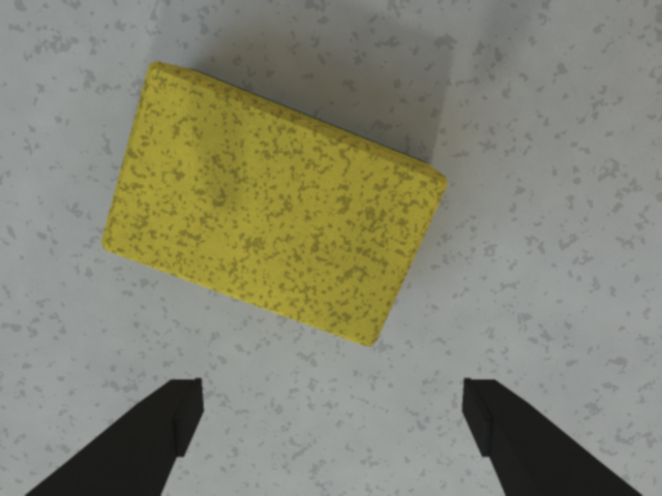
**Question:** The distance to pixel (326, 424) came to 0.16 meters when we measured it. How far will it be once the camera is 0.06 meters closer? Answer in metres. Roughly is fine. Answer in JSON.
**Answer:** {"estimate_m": 0.1}

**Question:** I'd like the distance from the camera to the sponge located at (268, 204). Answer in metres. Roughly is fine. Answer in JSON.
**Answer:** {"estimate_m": 0.11}

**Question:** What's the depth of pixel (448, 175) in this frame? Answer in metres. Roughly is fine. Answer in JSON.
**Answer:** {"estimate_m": 0.14}

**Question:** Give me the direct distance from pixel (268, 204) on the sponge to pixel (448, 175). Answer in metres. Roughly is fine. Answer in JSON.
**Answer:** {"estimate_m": 0.05}

